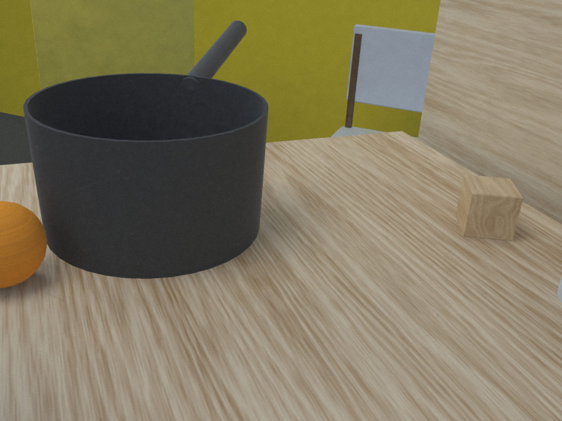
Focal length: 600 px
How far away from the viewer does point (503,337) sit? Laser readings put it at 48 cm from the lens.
48 cm.
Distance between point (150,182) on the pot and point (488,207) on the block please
34.5 cm.
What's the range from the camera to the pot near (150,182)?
48.4 cm.
